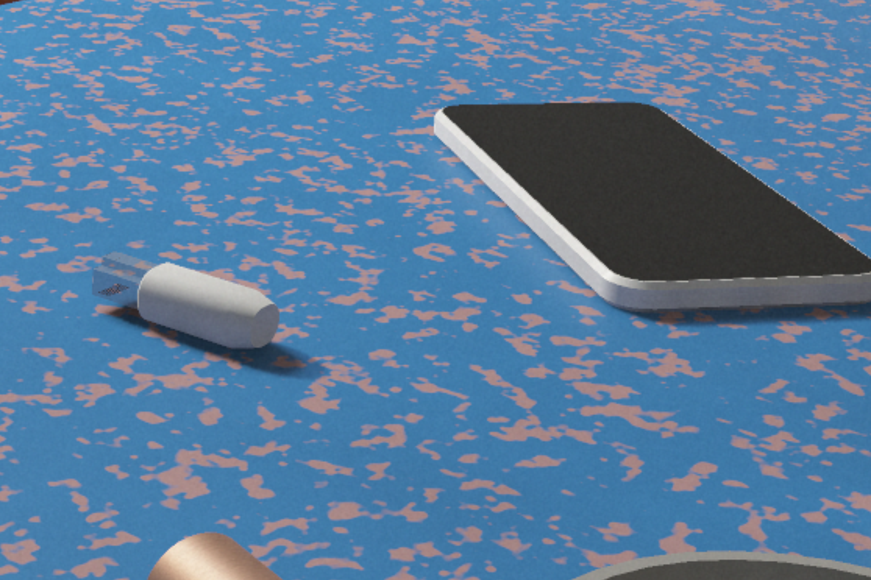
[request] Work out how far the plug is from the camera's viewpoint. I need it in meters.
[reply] 0.469 metres.
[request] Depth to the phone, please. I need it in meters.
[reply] 0.548 metres.
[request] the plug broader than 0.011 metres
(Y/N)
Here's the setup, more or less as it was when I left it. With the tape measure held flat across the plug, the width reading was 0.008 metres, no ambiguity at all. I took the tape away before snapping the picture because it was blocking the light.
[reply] N.
